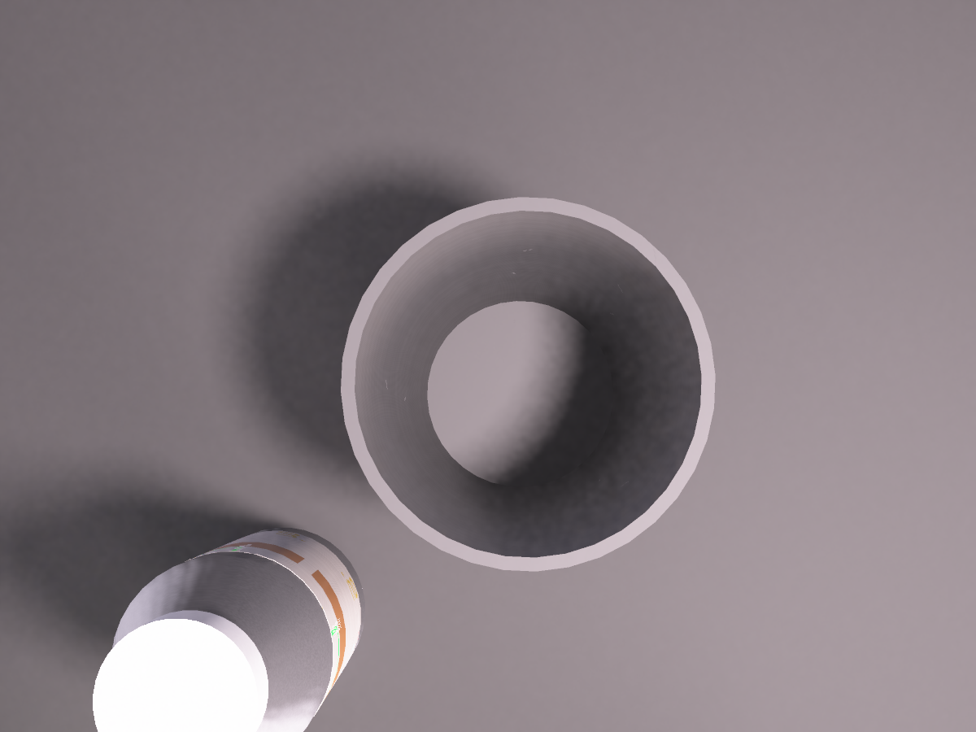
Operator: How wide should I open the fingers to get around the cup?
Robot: 8.1 centimetres.
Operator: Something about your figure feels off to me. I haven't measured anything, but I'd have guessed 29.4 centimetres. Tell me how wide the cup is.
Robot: 8.1 centimetres.
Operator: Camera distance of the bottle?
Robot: 27.5 centimetres.
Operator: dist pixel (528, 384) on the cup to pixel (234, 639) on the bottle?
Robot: 15.6 centimetres.
